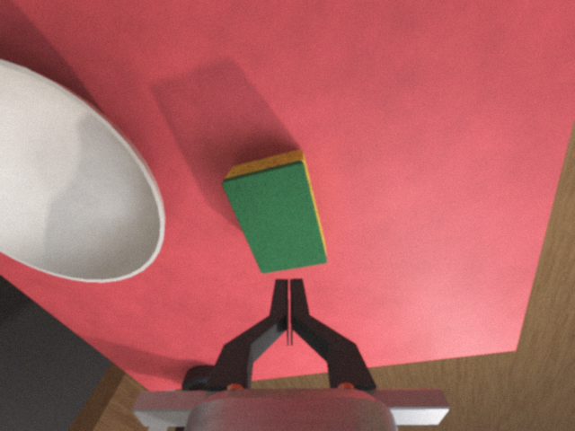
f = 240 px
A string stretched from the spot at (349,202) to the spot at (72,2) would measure 22.9 cm.
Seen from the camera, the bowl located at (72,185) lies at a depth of 20.8 cm.
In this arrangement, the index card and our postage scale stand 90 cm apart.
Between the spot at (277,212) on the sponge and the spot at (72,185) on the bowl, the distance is 18.4 cm.
